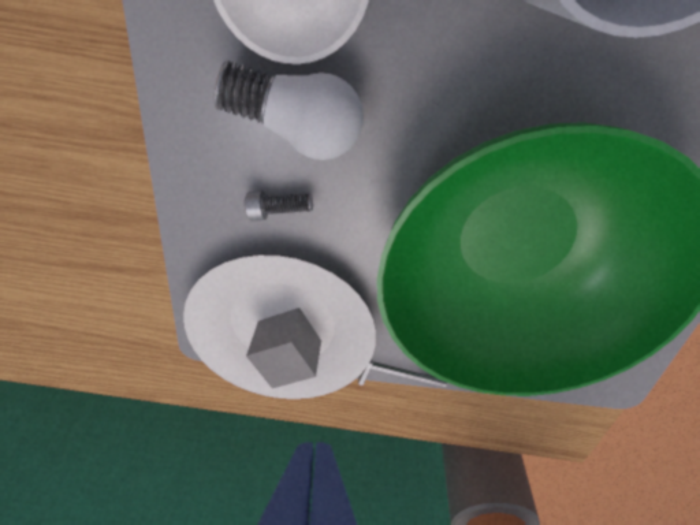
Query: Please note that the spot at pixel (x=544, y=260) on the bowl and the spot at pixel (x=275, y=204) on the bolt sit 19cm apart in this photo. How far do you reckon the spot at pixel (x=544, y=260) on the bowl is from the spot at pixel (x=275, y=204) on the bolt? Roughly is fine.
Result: 19cm
